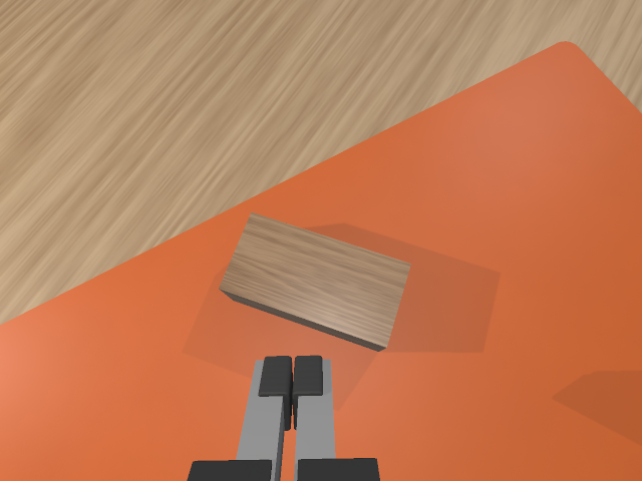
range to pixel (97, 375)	24 cm
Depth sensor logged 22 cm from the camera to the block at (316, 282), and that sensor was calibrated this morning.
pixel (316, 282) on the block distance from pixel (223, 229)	8 cm
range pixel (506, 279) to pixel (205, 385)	19 cm
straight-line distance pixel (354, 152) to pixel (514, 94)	12 cm
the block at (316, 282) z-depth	22 cm
